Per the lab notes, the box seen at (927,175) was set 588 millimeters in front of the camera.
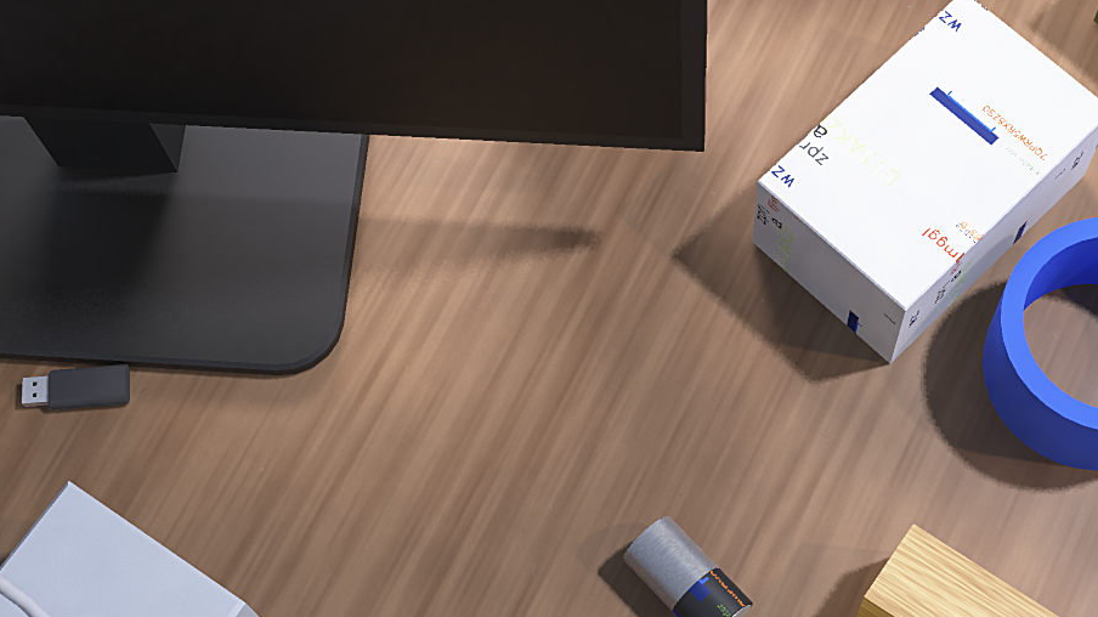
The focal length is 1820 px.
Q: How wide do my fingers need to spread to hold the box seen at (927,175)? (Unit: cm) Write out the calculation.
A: Distance from the camera ≈ 58.8 cm (from the question)
Endpoints: (853, 93), (1005, 250)
Apparent size = √((1005 − 853)² + (250 − 93)²) = 219 px
Physical size = distance from the camera × apparent size ÷ focal length = 58.8 × 219 ÷ 1820 = 7.1 cm
